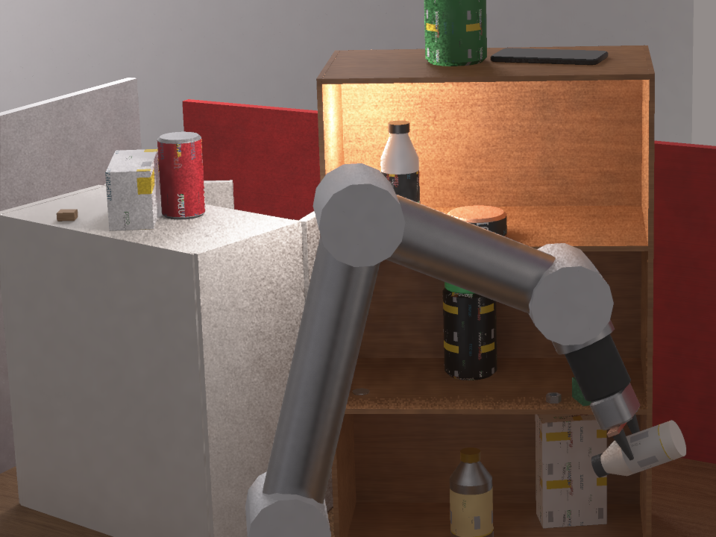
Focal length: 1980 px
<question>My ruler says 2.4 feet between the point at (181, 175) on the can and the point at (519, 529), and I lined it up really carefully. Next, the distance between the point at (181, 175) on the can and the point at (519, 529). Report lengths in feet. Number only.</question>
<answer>2.4</answer>
